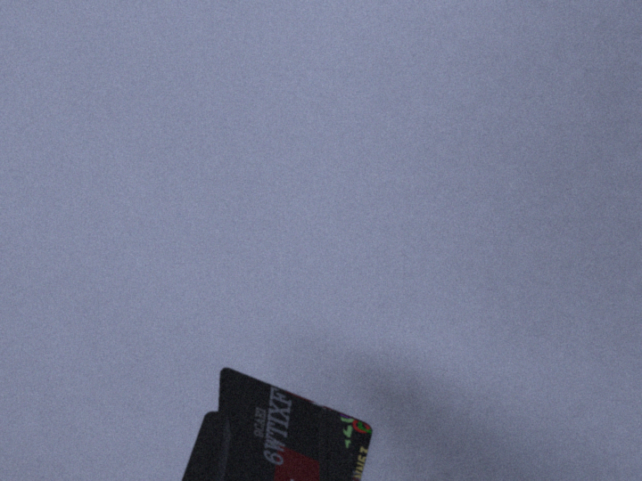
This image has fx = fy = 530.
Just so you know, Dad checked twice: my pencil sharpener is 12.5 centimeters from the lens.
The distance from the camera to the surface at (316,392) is 16.7 centimeters.
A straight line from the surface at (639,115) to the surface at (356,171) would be 6 centimeters long.
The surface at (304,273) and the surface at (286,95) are 4.9 centimeters apart.
